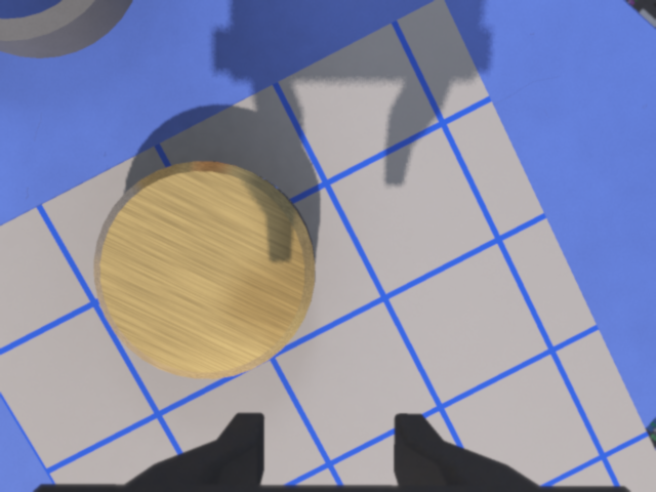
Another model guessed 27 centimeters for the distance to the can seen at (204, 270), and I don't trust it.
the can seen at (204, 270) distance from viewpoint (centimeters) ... 19.5
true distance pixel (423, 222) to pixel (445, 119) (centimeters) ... 4.7
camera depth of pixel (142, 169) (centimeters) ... 22.5
